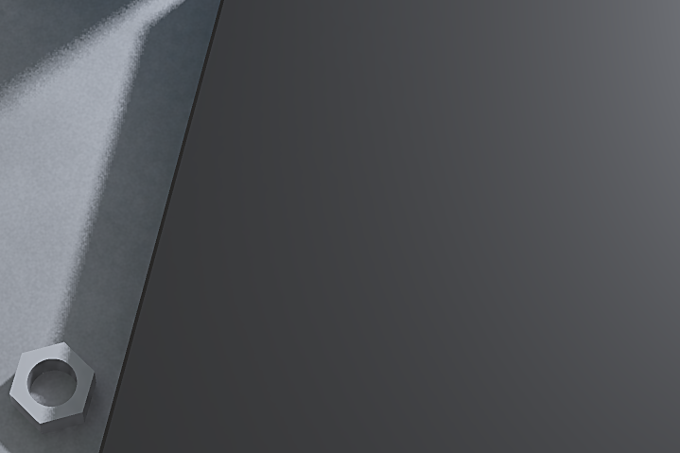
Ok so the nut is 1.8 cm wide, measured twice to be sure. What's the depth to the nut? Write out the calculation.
Real span = 1.8 cm (from the question)
Endpoints: (11, 398), (95, 377)
Apparent span = √((95 - 11)² + (398 - 377)²) = 87 px
Focal length ≈ 2660 px
Depth = focal length × real span / apparent span = 2660 × 1.8 / 87 = 55.0 cm
